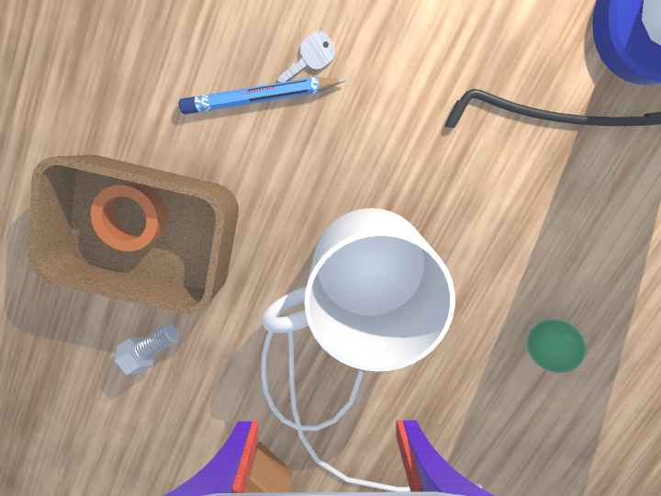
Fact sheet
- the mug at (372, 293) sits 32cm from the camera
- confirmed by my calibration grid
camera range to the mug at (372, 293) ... 32cm
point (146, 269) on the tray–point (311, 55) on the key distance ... 20.1cm
